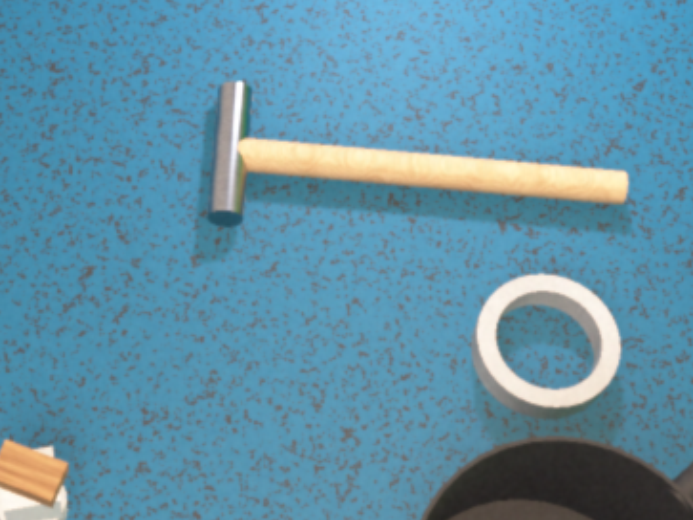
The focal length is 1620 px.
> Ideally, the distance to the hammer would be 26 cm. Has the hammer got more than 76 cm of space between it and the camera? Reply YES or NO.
YES.
